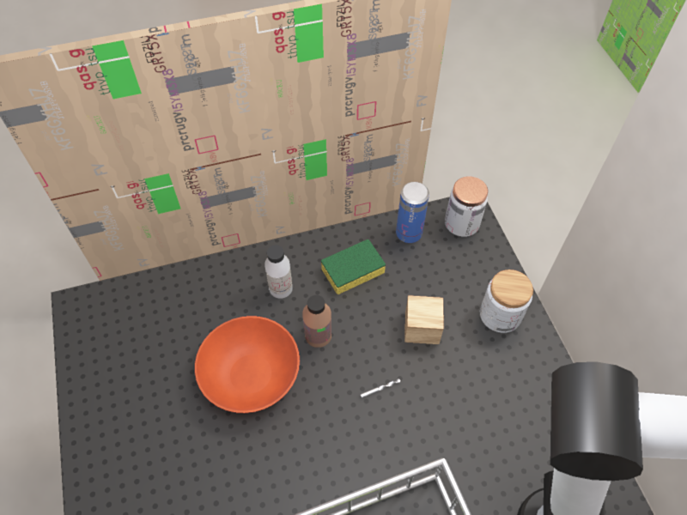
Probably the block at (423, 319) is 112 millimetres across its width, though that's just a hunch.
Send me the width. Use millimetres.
roughly 64 millimetres

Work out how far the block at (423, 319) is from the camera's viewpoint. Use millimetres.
roughly 1133 millimetres

